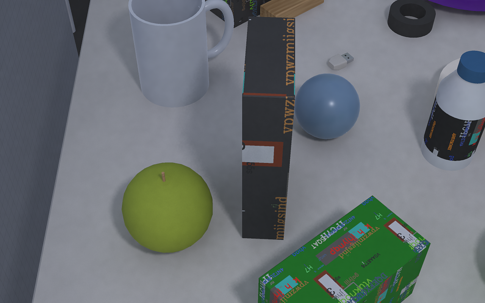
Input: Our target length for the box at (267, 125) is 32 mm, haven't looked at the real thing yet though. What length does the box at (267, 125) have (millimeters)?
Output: 199
